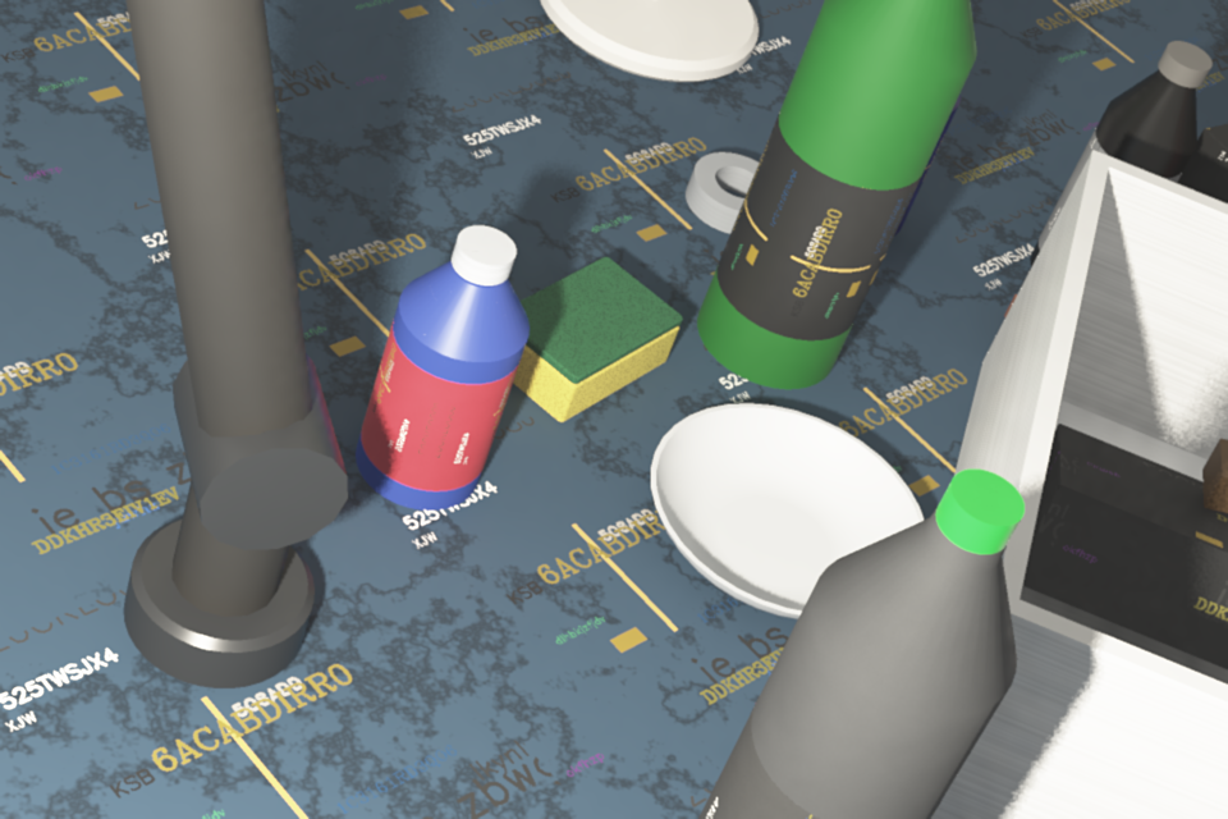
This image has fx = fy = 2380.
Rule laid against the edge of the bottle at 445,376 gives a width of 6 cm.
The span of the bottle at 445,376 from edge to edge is 6 cm.
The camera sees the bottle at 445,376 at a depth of 108.2 cm.
